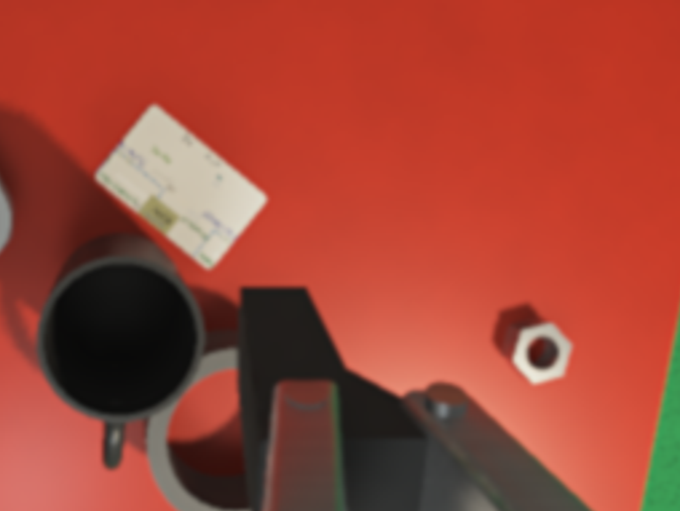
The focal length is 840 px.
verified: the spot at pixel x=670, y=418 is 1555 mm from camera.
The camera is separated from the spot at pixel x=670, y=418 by 1555 mm.
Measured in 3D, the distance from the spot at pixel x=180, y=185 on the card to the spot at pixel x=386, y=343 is 155 mm.
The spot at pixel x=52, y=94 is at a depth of 445 mm.
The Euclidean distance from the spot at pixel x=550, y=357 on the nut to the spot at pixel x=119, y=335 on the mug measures 256 mm.
